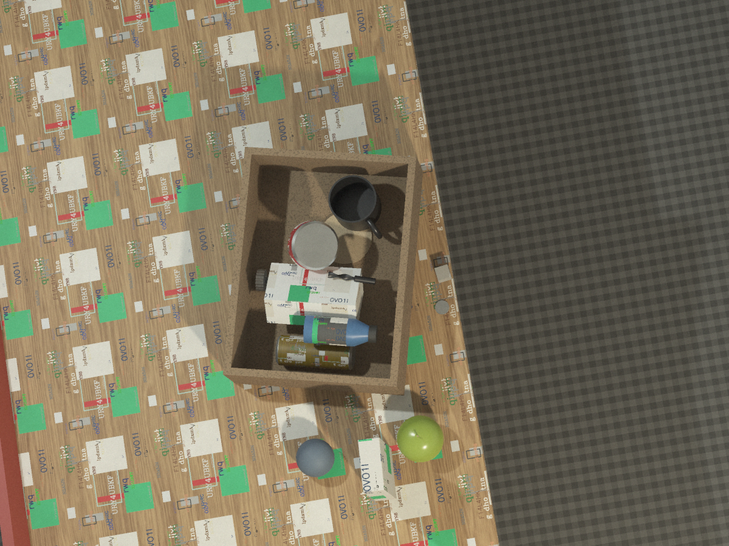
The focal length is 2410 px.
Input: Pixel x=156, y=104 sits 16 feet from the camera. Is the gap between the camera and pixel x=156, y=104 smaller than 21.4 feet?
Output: yes
